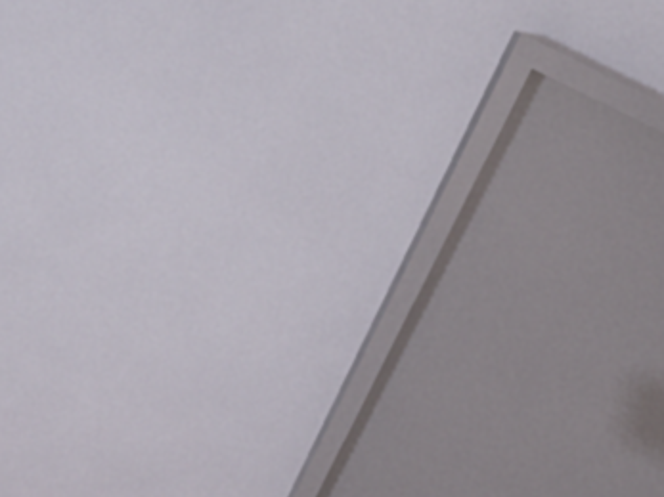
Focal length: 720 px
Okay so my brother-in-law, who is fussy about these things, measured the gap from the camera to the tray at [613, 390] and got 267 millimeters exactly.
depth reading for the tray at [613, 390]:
267 millimeters
